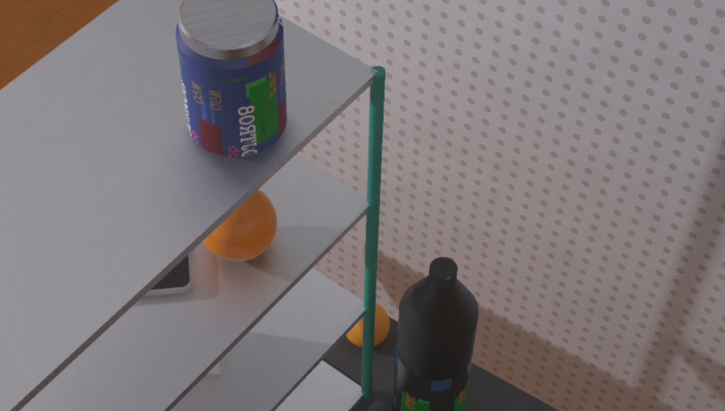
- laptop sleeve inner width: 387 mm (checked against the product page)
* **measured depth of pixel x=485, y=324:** 2119 mm
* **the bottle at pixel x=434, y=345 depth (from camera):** 1426 mm
